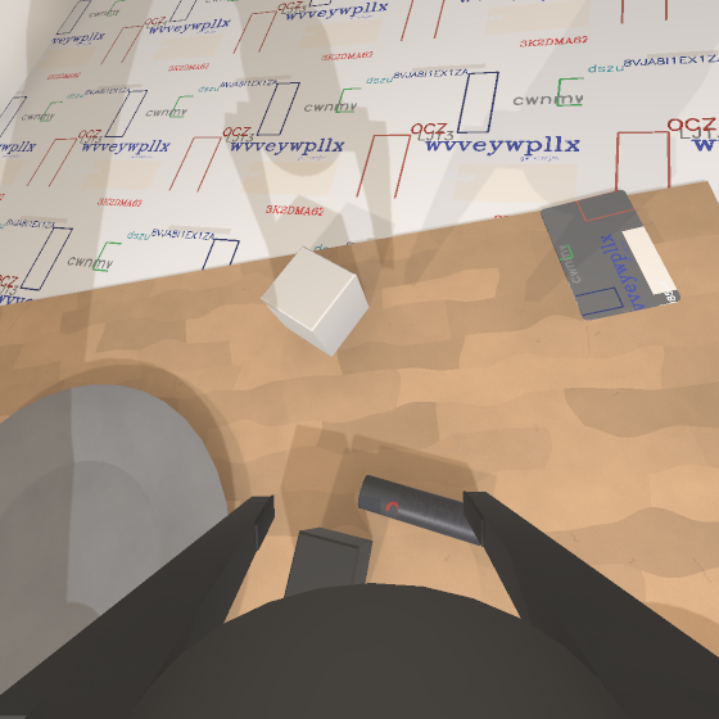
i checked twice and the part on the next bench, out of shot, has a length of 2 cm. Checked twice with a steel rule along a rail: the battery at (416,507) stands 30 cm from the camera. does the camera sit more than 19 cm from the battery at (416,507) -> yes
